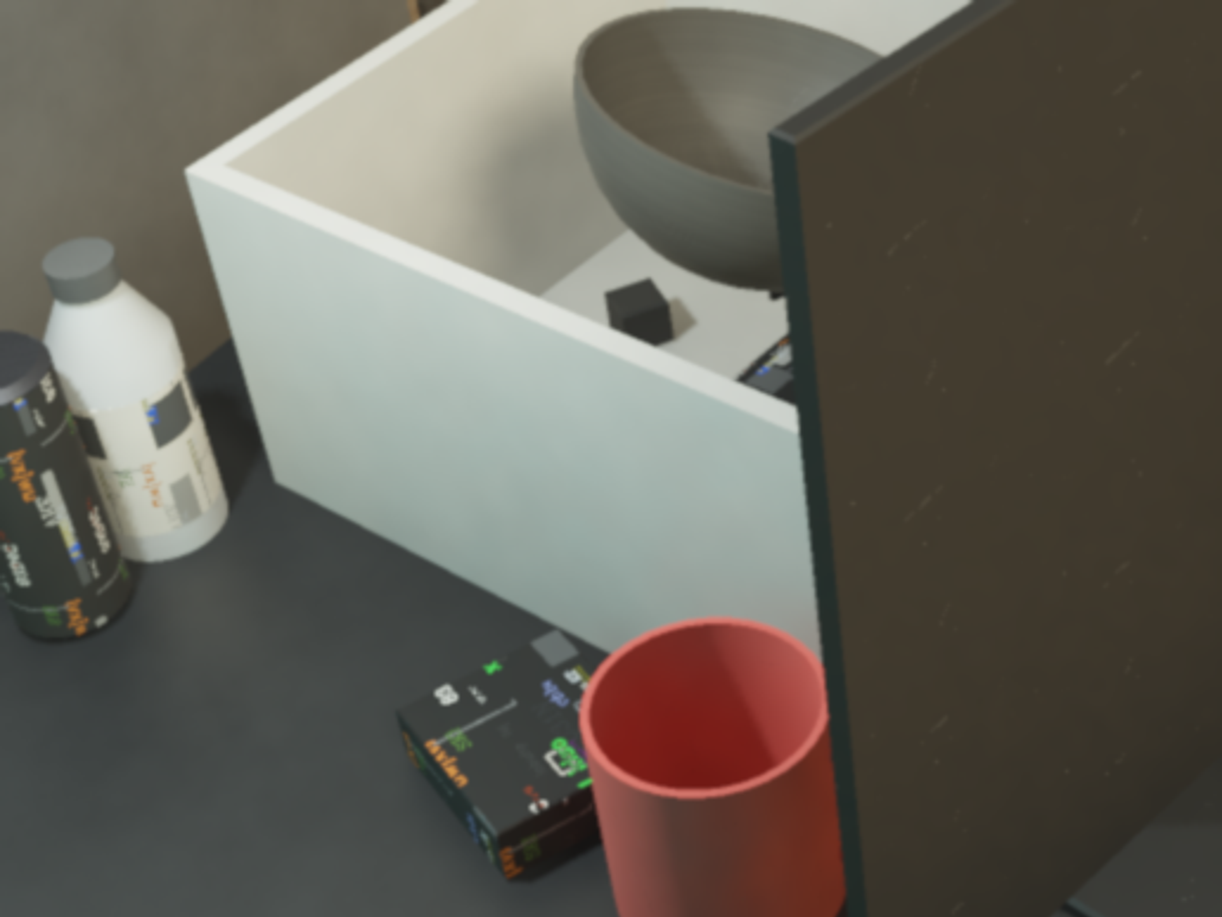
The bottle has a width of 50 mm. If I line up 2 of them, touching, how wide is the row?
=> 100 mm
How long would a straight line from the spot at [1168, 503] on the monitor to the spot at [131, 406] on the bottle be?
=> Approximately 519 mm
